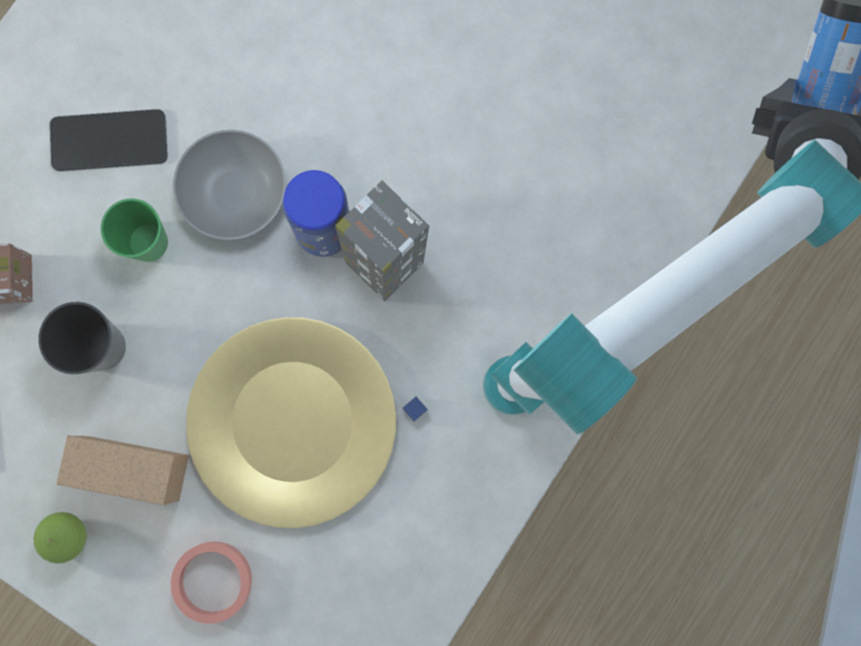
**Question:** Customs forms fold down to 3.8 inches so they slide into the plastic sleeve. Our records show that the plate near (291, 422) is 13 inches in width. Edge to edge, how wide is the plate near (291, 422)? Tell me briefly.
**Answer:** 13 inches

